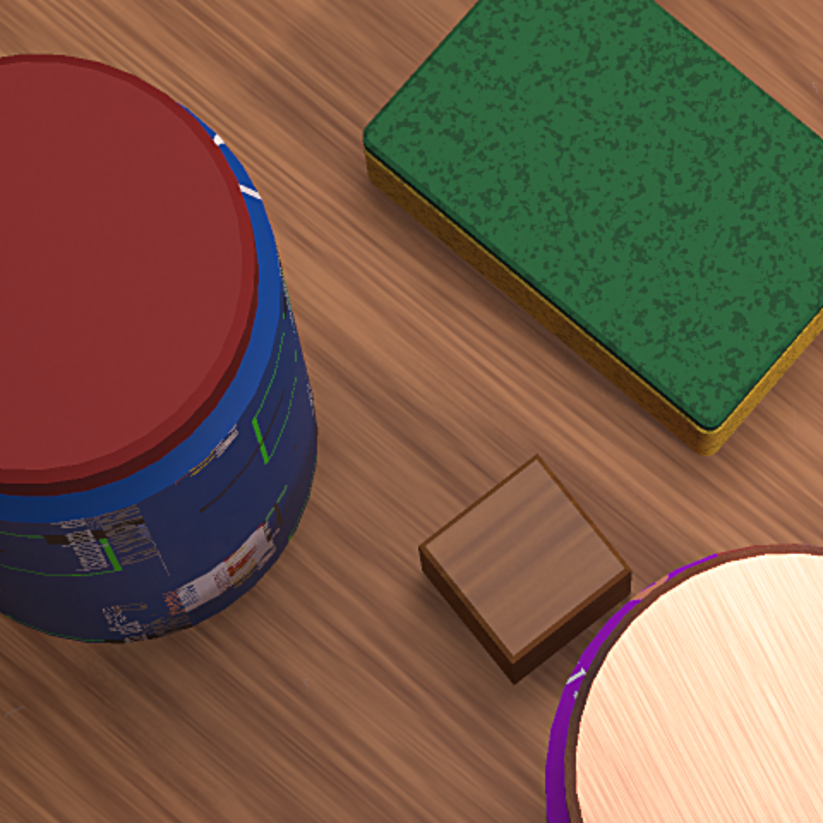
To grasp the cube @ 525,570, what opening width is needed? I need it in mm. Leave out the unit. 32
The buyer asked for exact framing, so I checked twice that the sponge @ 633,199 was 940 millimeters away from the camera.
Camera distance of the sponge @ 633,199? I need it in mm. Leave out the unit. 940
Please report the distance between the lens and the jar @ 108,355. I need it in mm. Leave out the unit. 806
